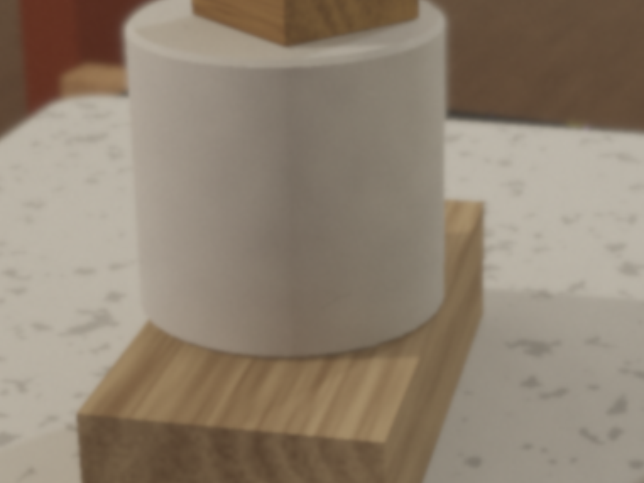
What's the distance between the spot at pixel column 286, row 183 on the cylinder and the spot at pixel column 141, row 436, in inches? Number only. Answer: 2.1
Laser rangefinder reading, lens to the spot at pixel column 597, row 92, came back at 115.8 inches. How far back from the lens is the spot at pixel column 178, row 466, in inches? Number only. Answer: 13.2
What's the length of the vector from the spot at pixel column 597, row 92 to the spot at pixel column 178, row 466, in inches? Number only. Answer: 104.8
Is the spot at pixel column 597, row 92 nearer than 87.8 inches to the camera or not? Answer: Nope
